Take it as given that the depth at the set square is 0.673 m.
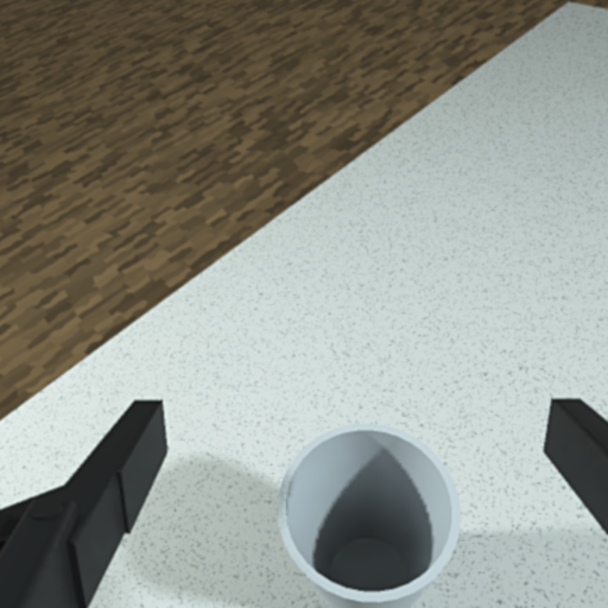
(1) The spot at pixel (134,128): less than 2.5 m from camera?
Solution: Yes.
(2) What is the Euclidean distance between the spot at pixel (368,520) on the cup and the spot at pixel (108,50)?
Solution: 2.792 m.
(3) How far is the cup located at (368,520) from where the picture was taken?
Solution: 0.262 m.
